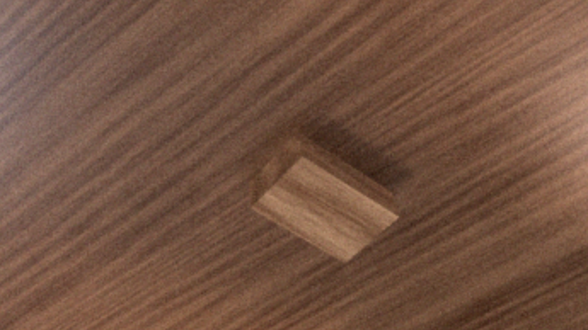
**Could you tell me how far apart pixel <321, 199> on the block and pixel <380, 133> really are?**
29 millimeters

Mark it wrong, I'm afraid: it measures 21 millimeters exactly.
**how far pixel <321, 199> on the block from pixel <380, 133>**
21 millimeters

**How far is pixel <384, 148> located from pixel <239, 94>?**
38 millimeters

